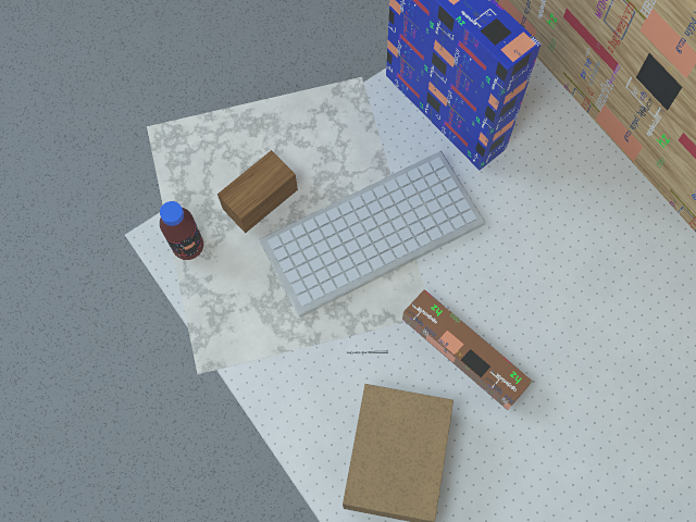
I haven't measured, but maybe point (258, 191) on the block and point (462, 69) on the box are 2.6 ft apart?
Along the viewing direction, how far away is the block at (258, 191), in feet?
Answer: 4.3 ft
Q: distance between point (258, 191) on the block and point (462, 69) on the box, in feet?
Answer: 1.1 ft
